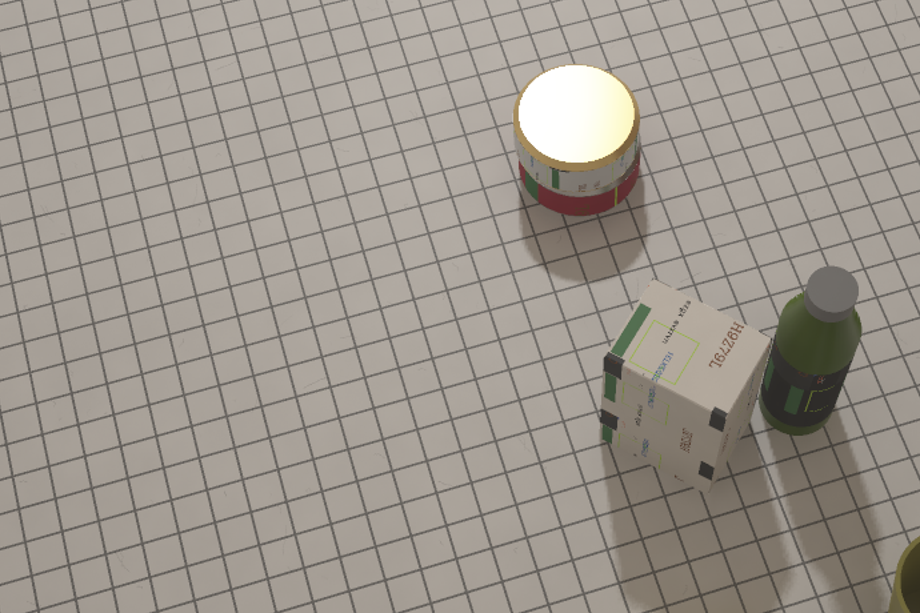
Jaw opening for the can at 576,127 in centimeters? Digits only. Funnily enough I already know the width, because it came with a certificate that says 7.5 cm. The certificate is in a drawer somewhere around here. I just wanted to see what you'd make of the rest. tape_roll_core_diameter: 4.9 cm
7.5
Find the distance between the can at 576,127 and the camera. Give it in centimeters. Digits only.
97.2
